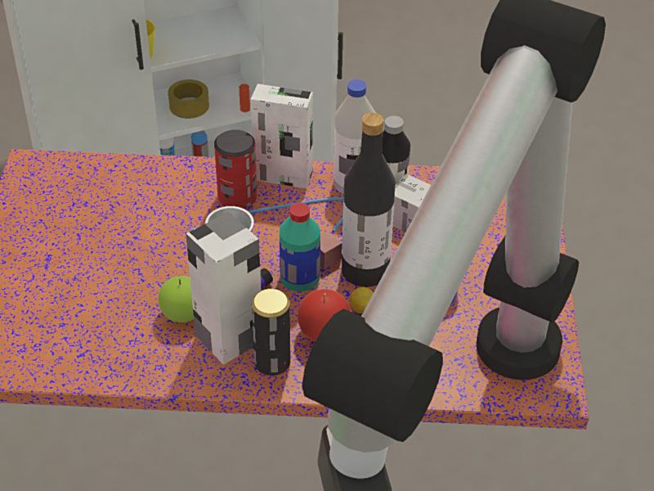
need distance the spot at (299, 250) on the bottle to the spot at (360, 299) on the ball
0.12 m
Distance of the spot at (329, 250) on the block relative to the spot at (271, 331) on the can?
0.25 m
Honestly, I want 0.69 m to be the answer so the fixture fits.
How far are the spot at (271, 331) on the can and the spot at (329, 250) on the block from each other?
0.25 m
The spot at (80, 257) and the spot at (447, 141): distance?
1.7 m
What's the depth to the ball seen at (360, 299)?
1.81 m
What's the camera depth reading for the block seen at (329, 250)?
1.89 m
